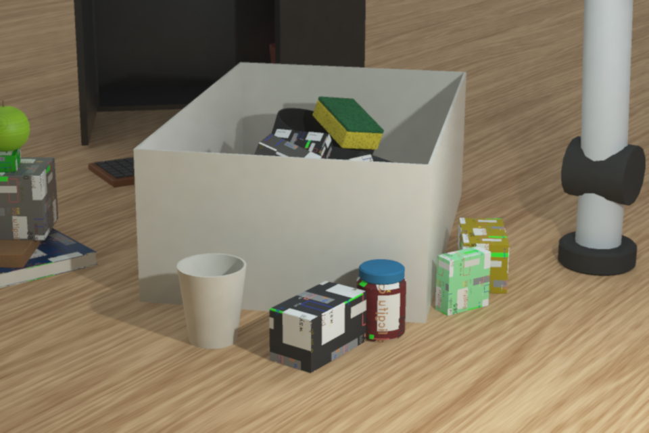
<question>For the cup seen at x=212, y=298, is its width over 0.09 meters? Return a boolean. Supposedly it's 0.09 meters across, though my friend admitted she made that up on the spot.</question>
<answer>False.</answer>
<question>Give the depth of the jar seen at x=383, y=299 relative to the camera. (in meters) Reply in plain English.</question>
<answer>It's 1.66 meters away.</answer>
